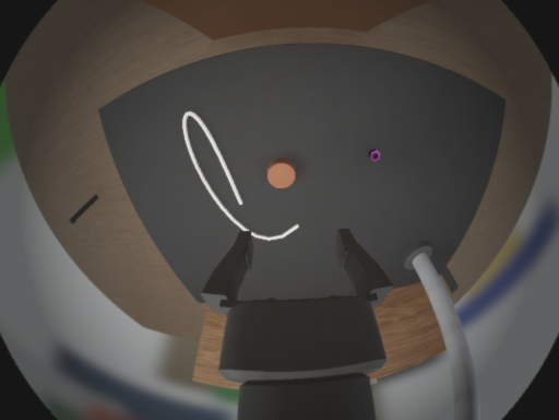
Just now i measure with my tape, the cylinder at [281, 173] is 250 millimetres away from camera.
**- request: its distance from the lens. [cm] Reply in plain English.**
The cylinder at [281, 173] has a depth from the camera of 25 cm.

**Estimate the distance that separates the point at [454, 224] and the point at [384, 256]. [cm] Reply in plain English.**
The point at [454, 224] and the point at [384, 256] are 21.9 cm apart.

